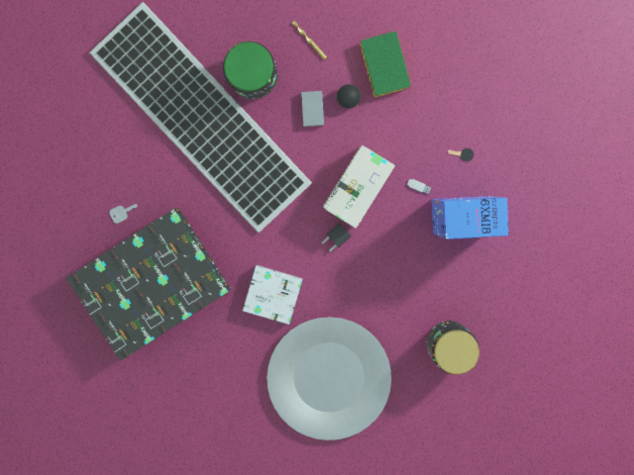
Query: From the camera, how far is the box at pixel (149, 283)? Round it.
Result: 6 ft
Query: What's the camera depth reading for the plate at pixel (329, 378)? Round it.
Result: 6 ft
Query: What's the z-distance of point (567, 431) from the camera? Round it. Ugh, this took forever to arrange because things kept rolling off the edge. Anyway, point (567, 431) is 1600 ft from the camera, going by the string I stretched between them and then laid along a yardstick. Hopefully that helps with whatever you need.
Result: Roughly 6 ft. The 1600 ft figure must have the wrong number or unit.
